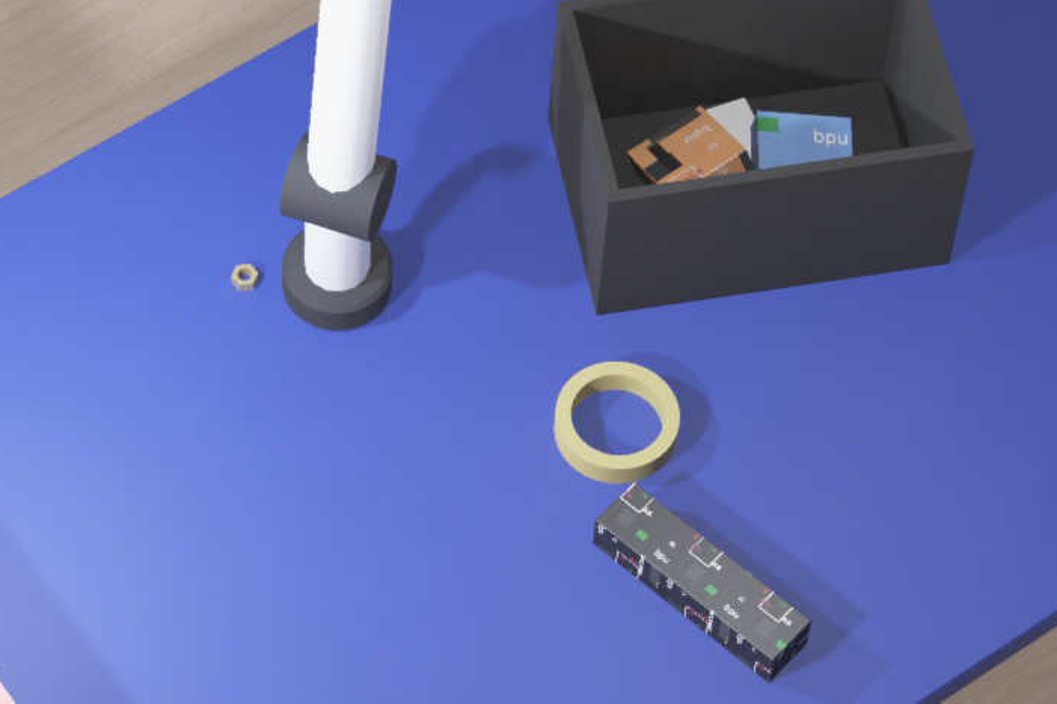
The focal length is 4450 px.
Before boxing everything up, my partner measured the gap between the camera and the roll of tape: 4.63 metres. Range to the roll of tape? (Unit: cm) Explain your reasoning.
Distance from the camera ~ 463.0 cm (from the question)
No estimate is needed, so the answer is 463.0 cm.
